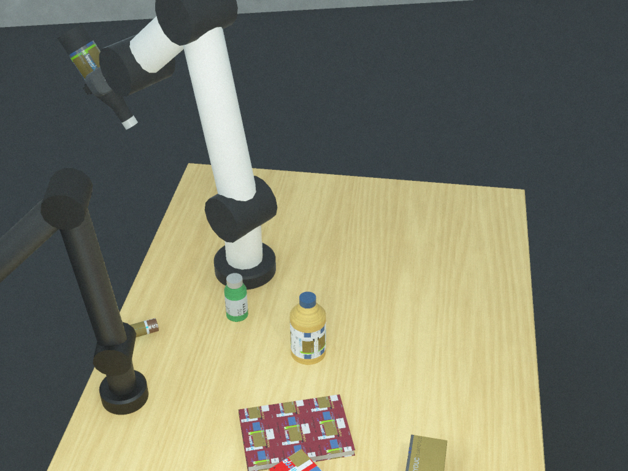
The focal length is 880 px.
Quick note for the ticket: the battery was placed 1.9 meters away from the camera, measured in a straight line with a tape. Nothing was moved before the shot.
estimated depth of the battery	1.9 meters
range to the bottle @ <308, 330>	1.78 meters
